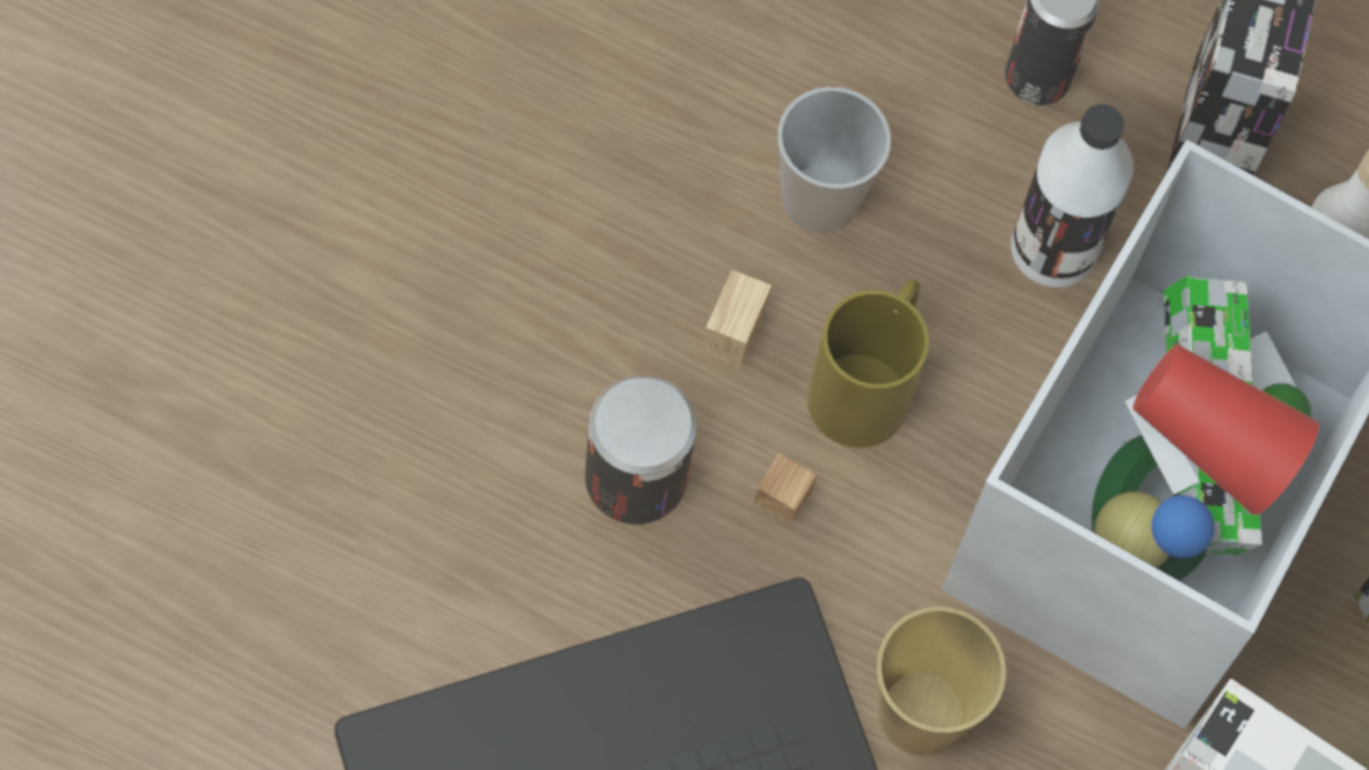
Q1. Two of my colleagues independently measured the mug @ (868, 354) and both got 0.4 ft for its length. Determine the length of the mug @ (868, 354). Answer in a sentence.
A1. It's 0.4 ft long.

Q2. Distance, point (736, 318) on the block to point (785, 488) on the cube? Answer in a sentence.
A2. It comes to 0.4 ft.

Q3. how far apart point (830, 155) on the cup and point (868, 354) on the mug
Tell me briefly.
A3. 0.5 ft

